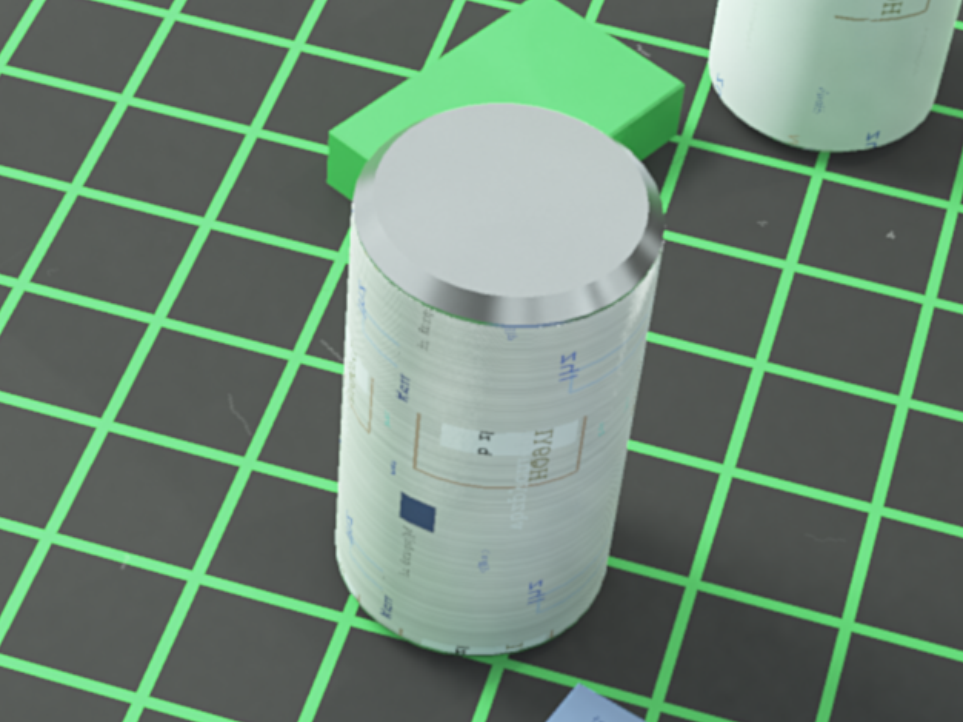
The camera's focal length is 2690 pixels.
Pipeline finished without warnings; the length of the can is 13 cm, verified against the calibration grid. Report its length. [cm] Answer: 13 cm
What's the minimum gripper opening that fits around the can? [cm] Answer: 6.3 cm
